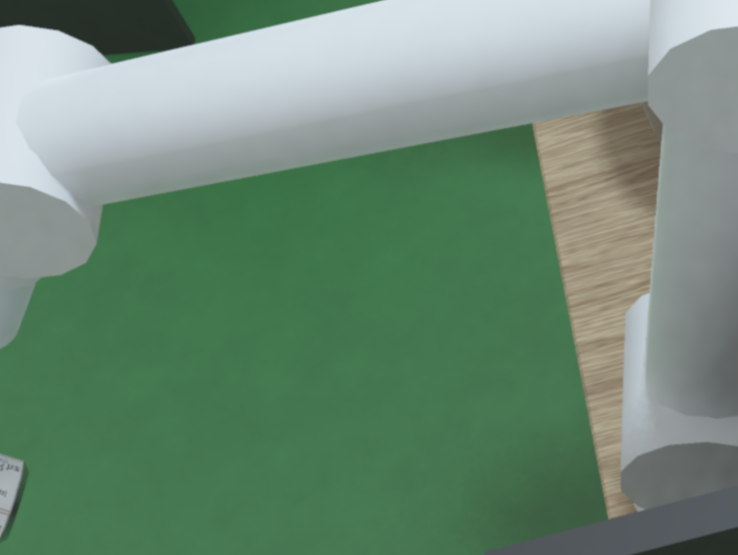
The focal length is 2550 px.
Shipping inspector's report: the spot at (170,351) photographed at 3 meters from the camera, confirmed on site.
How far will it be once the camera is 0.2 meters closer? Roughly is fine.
2.8 meters
